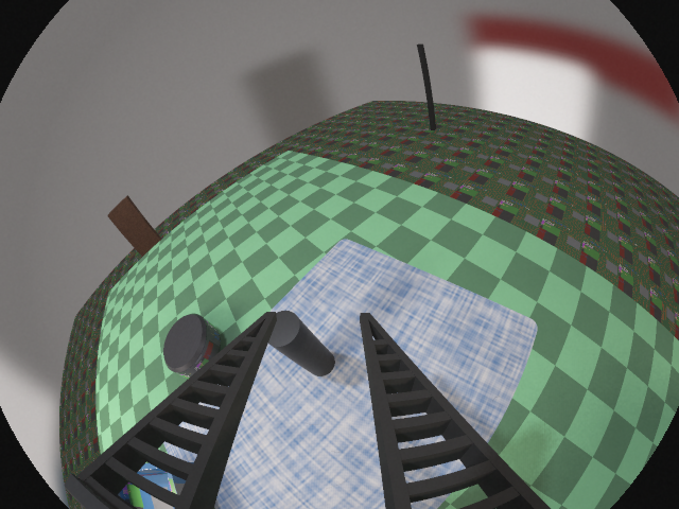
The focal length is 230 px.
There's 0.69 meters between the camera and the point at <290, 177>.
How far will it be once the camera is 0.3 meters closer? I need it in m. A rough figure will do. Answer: 0.39 meters
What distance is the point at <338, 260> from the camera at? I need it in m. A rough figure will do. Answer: 0.39 meters
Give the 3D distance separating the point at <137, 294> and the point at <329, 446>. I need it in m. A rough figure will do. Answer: 0.71 meters
